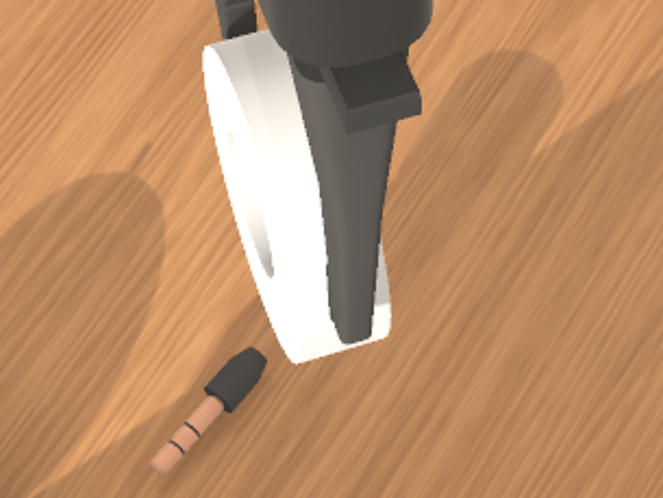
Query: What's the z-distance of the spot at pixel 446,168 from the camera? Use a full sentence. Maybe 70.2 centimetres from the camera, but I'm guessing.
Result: In camera coordinates, the spot at pixel 446,168 has a depth of 79.4 centimetres.
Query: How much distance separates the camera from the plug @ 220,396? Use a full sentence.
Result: The plug @ 220,396 has a depth from the camera of 75 centimetres.
